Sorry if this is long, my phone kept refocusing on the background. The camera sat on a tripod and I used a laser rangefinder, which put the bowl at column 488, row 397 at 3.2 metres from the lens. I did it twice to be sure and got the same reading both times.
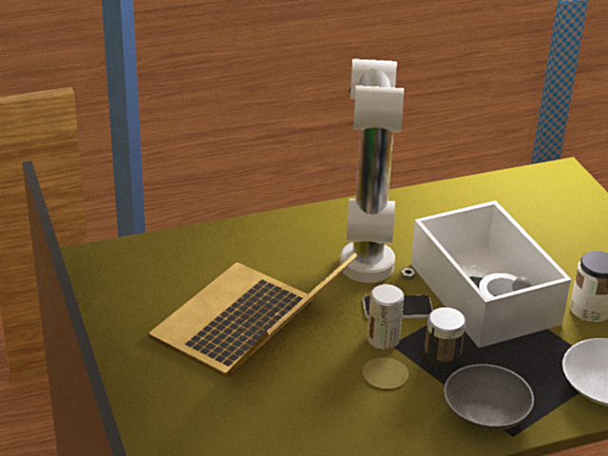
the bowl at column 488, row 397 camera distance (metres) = 3.2
